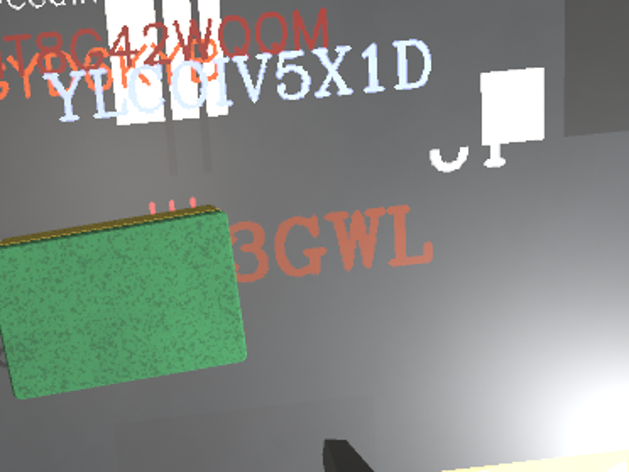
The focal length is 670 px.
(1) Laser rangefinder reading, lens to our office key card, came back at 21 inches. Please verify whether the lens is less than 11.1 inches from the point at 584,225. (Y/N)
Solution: N.
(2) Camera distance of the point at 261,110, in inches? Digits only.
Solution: 11.9
